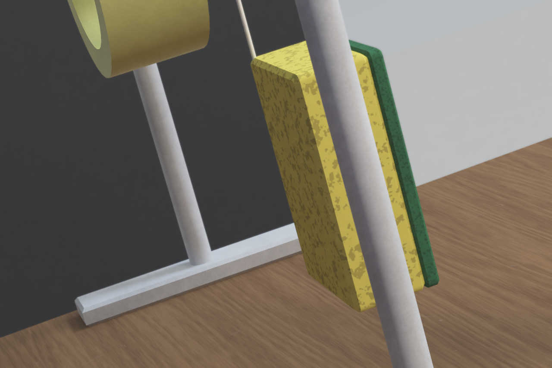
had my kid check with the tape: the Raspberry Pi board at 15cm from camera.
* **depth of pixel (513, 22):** 507cm
